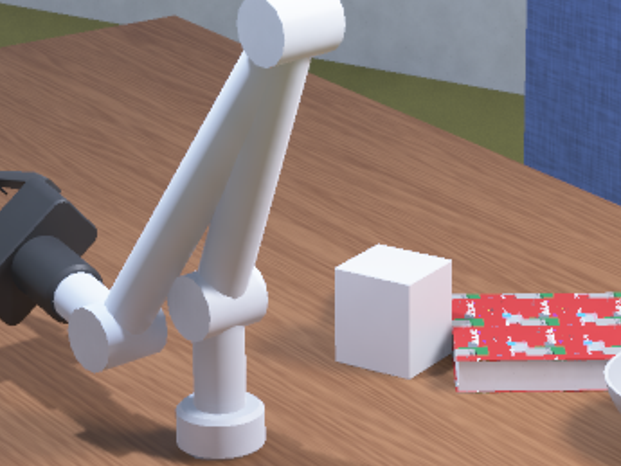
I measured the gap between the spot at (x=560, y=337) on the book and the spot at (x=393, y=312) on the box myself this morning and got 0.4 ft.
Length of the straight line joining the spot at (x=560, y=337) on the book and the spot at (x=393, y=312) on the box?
0.4 ft
